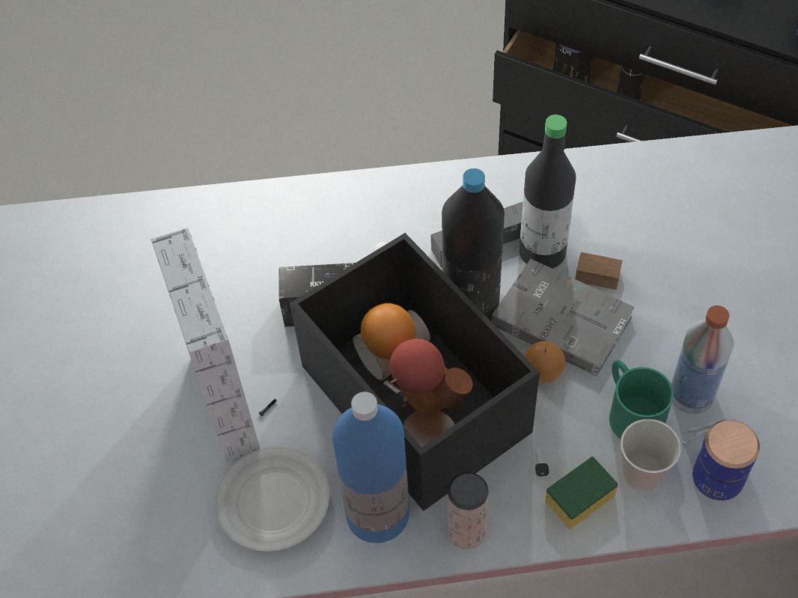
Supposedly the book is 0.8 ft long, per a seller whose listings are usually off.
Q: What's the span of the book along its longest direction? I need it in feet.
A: 0.6
